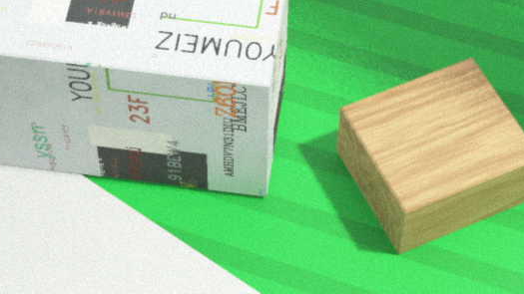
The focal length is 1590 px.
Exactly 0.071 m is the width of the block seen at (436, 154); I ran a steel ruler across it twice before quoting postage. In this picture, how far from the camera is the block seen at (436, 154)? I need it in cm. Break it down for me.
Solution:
Real size = 7.1 cm, as given
Opposite edges: (357, 186), (515, 120)
Size in the image = sqrt((515 - 357)**2 + (186 - 120)**2) = 171 px
Distance from the camera = focal length * real size / size in the image = 1590 * 7.1 / 171 = 66.0 cm
